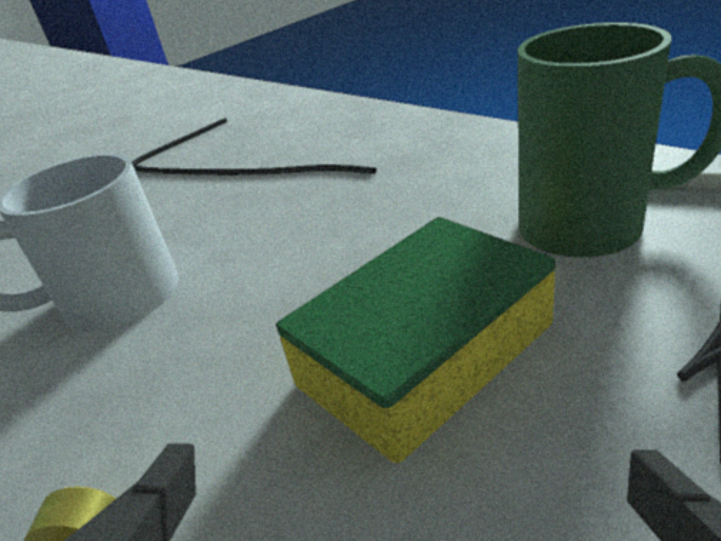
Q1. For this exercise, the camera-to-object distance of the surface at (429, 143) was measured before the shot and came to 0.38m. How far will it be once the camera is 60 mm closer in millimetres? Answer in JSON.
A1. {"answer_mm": 320}

